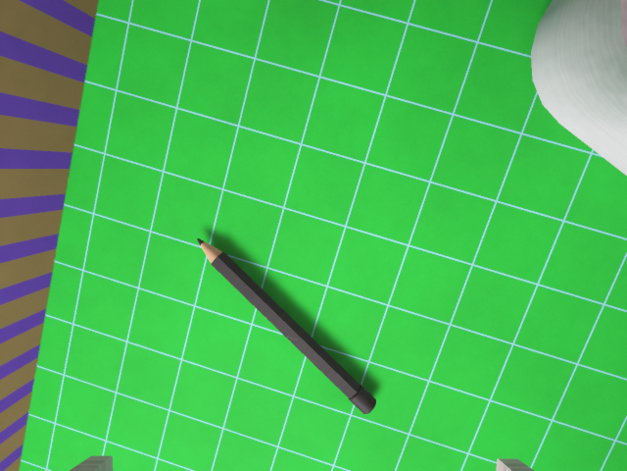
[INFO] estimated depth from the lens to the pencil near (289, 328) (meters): 0.224
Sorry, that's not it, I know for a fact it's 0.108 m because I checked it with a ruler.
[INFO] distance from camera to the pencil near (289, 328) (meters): 0.108
